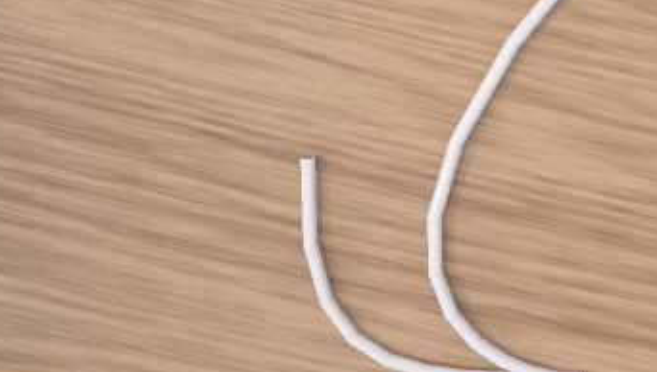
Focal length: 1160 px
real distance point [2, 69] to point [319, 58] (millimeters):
96
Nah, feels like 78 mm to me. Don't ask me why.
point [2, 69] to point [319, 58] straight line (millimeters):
96
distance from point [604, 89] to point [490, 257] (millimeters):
63
